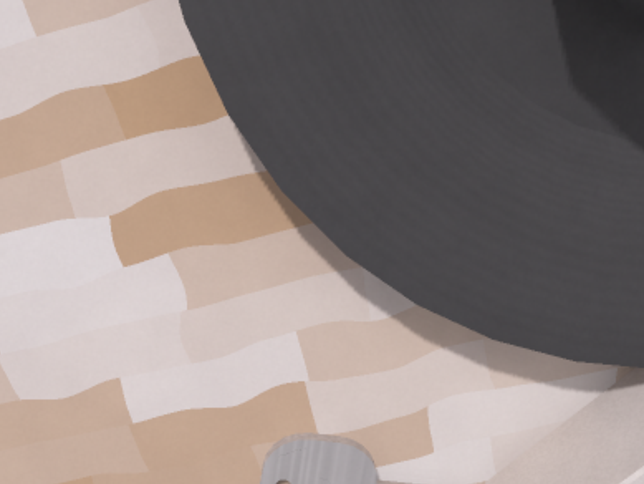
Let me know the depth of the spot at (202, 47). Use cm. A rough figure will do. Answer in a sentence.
The depth of the spot at (202, 47) is 15 cm.
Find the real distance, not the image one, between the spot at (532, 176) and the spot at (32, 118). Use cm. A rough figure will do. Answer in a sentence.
The straight-line distance between the spot at (532, 176) and the spot at (32, 118) is 10 cm.
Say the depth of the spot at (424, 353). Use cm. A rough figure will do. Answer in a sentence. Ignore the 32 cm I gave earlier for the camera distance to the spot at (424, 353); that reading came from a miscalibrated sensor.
The range from the camera to the spot at (424, 353) is 19 cm.
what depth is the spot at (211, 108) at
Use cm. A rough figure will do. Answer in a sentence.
The distance from the camera to the spot at (211, 108) is 17 cm.
